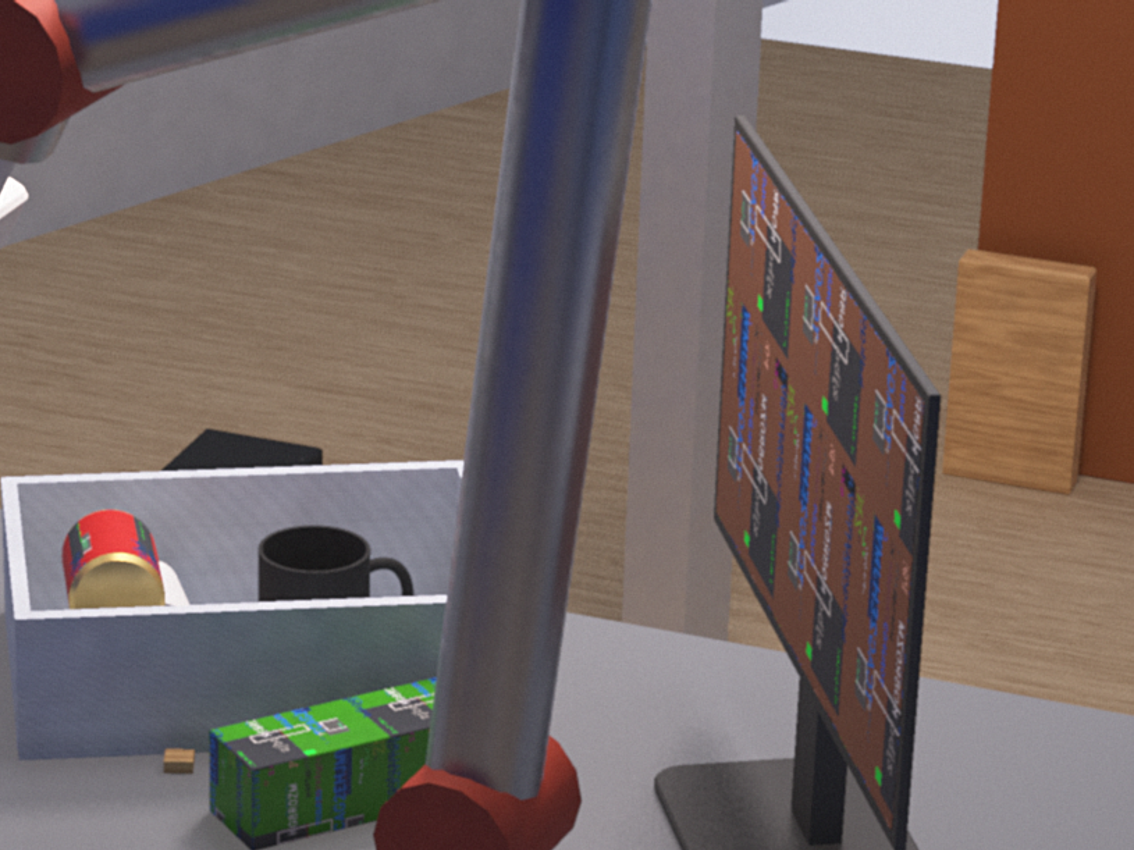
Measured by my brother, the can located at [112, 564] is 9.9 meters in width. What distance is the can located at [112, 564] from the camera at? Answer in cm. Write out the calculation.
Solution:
9.9 meters can't be right, so I'll go by the picture.
Physical size: about 7.3 cm
Edge pixels: (63, 562), (156, 556)
Size in the image = sqrt((156 - 63)^2 + (562 - 556)^2) = 93 px
Focal length: about 4310 px
Distance from the camera = focal length * physical size / size in the image = 4310 * 7.3 / 93 = 338.3 cm
